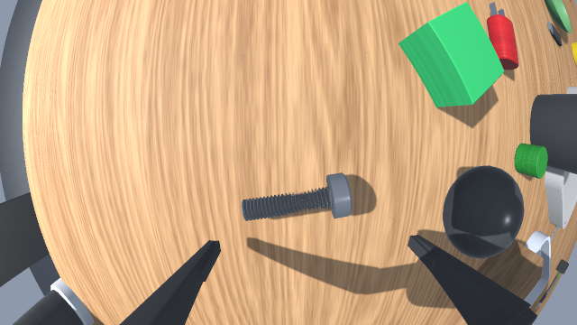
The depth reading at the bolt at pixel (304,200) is 0.104 meters.
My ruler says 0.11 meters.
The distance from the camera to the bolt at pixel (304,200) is 0.11 meters.
